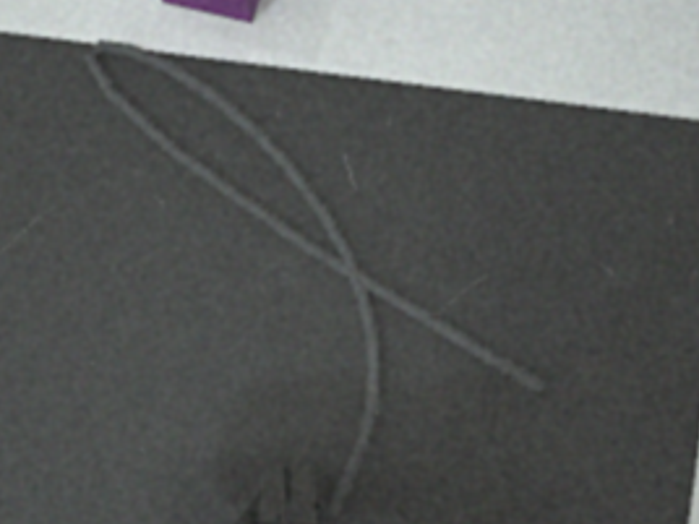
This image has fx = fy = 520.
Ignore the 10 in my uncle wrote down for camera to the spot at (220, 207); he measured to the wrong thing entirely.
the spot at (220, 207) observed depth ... 8 in
